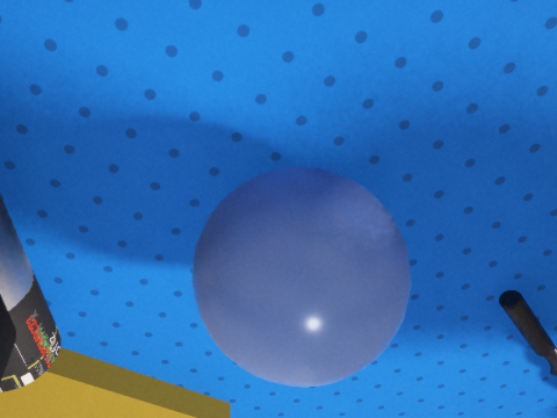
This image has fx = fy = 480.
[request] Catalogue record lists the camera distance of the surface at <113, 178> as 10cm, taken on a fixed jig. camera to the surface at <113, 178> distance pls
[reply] The camera is separated from the surface at <113, 178> by 10cm.
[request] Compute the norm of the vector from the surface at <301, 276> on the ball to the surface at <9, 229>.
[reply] The vector from the surface at <301, 276> on the ball to the surface at <9, 229> has a length of 6cm.
